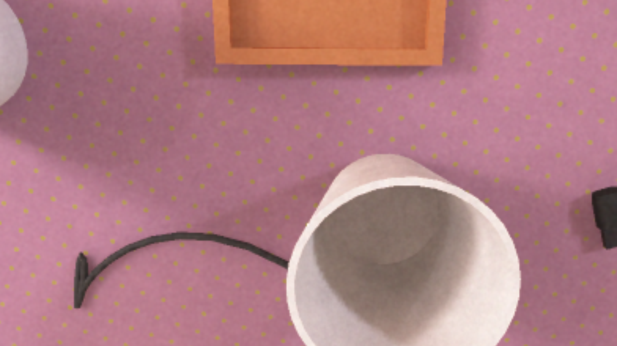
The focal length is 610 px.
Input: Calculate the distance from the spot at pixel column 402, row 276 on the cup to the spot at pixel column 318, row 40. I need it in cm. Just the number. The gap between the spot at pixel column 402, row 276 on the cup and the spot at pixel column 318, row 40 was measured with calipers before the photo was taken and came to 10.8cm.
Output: 10.8
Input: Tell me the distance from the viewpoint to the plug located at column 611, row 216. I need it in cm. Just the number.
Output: 26.6
